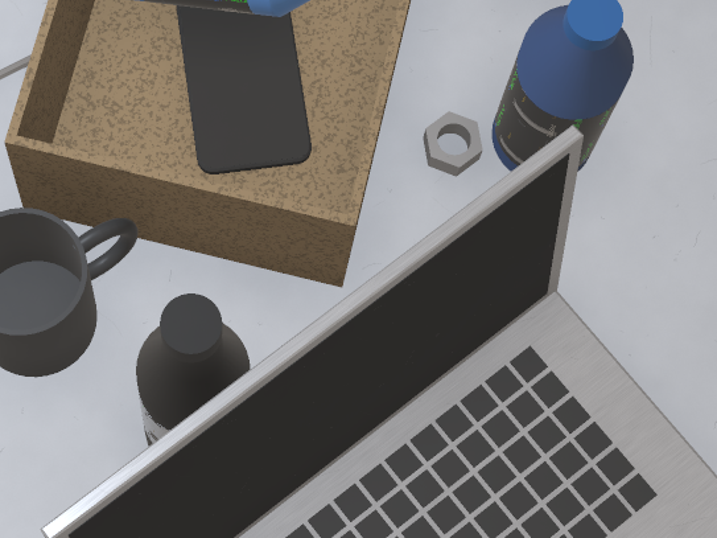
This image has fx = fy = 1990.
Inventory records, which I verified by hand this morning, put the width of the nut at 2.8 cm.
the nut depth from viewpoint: 93.4 cm
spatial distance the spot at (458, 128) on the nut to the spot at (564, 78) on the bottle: 10.8 cm
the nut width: 2.8 cm
